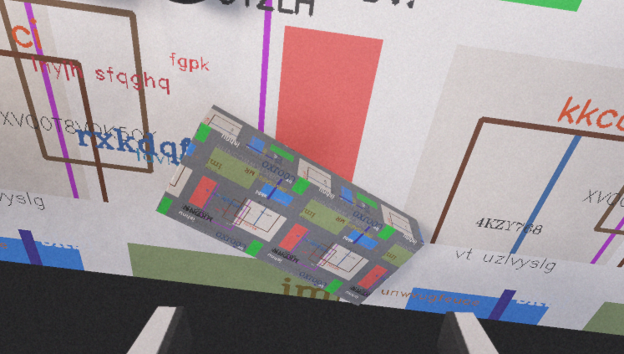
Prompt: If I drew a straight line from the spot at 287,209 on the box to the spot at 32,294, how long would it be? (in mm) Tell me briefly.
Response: About 1417 mm.

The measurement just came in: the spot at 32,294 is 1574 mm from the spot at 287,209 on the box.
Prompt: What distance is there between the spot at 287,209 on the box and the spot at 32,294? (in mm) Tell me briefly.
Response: 1574 mm, going by the figure you gave.

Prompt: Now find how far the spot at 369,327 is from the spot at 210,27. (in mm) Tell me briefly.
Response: 1377 mm

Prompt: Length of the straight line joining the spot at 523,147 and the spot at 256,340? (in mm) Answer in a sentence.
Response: I get 1437 mm.

